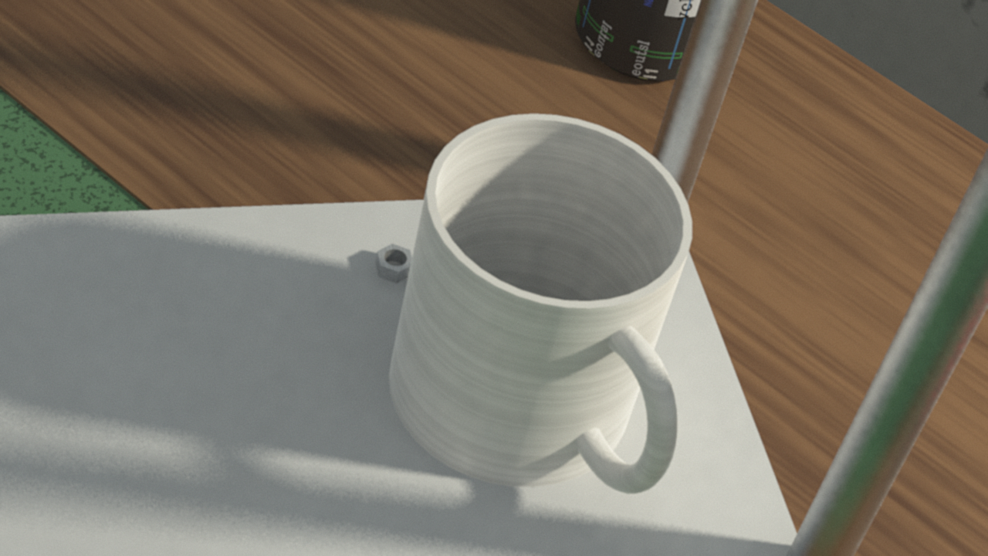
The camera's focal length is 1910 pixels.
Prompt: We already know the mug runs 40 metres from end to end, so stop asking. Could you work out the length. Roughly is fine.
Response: That 40 metres doesn't fit this picture. I'd estimate 0.13 metres.

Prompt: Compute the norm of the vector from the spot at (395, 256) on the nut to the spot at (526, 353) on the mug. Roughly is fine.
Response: roughly 0.13 metres

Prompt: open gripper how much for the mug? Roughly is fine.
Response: roughly 0.09 metres

